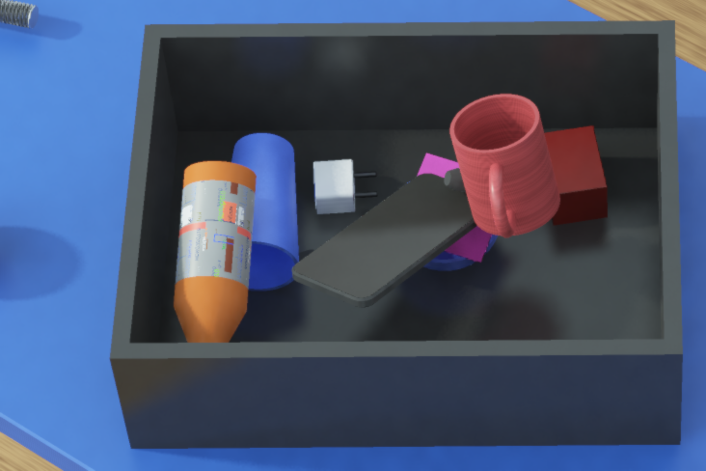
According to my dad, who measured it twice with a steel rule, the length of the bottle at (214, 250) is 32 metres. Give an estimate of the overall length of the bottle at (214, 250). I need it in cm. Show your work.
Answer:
32 metres can't be right, so I'll go by the picture.
Depth ~ 230.0 cm
Edge pixels: (207, 341), (221, 161)
Size in pixels = sqrt((221 - 207)**2 + (341 - 161)**2) = 181 px
Focal length ~ 3190 px
Actual size = depth * size in pixels / focal length = 230.0 * 181 / 3190 = 13.1 cm
